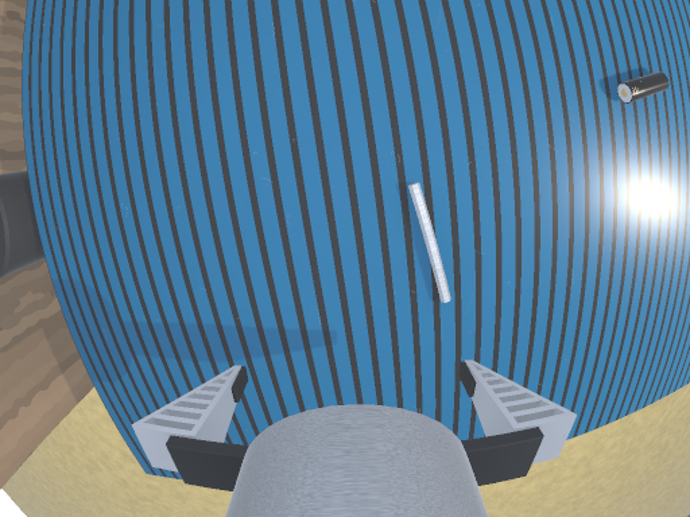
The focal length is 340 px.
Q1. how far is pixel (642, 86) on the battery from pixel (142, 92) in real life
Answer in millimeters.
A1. ~318 millimeters

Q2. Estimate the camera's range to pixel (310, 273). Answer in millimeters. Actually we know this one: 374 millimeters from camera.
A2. It's 374 millimeters away.

